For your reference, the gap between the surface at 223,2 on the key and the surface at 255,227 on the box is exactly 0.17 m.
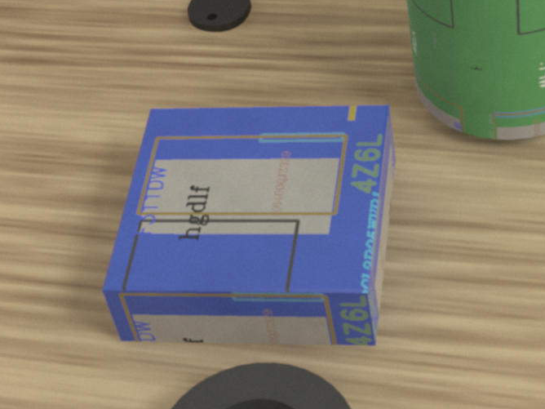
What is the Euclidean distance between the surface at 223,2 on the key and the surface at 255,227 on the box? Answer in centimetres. 17 centimeters.
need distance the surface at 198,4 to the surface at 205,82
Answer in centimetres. 5 centimeters.
